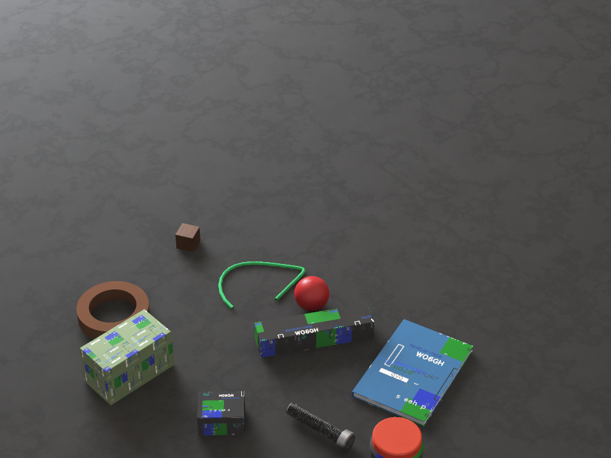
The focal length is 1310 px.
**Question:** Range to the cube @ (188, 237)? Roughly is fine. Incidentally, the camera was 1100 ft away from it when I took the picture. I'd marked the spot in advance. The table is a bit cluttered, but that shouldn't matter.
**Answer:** About 7 ft, going by the photo. Is 1100 ft a typo?

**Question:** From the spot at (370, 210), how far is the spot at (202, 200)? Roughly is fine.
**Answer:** 1 ft

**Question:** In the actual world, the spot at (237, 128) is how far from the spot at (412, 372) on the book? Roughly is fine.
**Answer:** 2 ft

